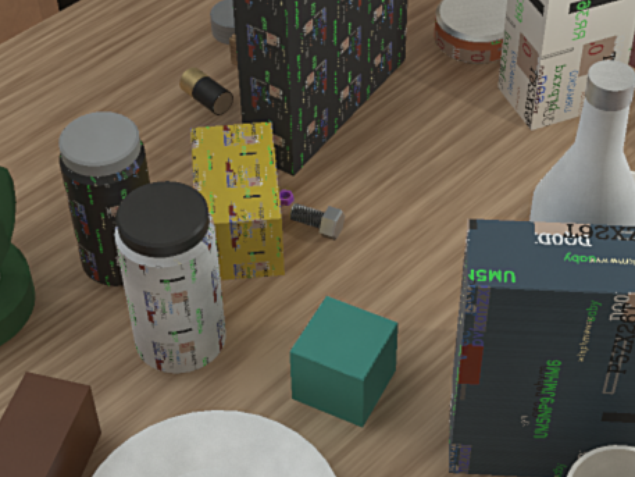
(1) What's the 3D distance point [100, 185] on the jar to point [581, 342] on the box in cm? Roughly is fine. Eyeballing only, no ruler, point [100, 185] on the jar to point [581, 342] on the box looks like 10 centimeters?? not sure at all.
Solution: 39
